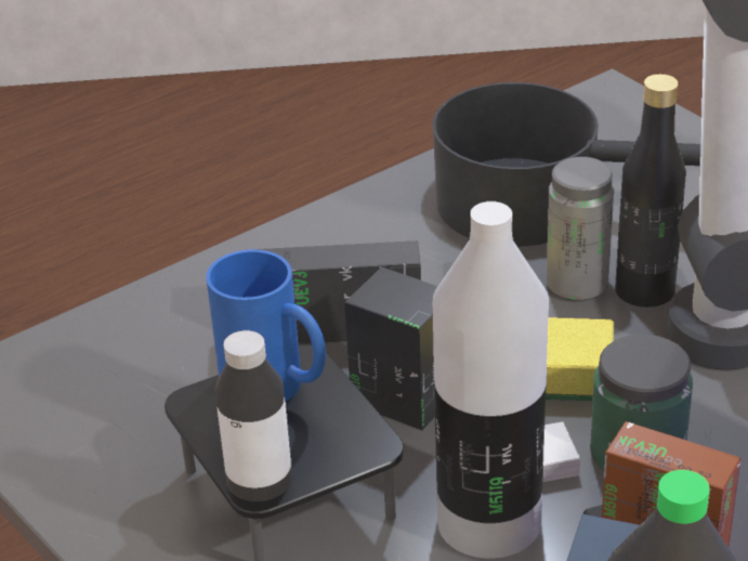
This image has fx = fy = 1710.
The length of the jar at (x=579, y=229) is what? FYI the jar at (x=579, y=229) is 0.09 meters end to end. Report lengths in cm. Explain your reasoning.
Actual span ~ 9.0 cm, as given
There's nothing to calculate: the length is 9.0 cm.
